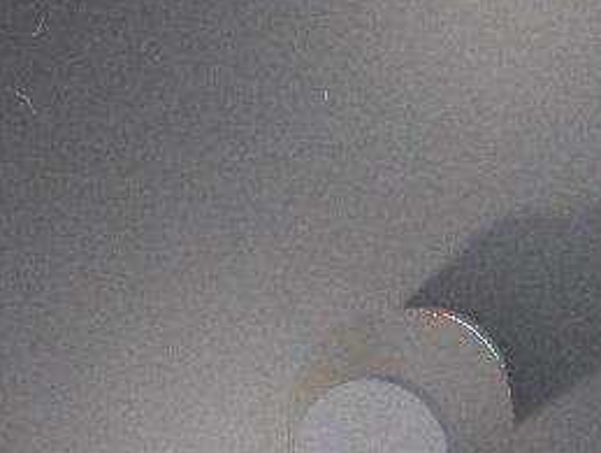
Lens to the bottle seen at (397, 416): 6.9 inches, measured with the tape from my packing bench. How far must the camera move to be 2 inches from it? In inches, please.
4.9 inches.
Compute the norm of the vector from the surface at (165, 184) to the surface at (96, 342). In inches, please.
3.2 inches.
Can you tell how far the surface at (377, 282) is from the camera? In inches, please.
13.4 inches.
